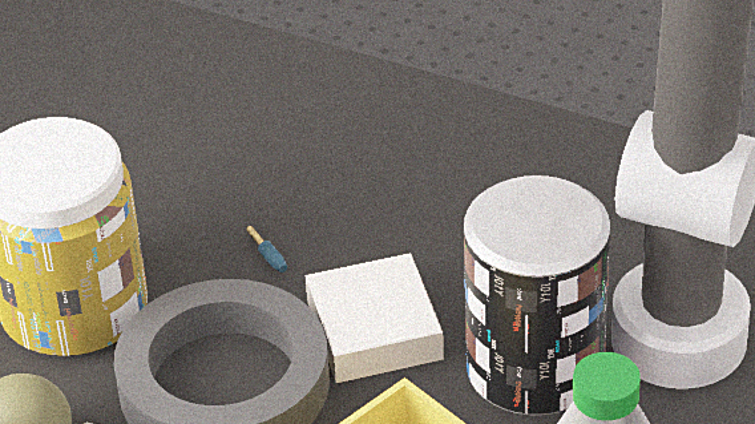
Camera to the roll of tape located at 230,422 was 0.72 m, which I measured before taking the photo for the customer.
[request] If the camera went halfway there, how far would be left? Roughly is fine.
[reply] 0.36 m
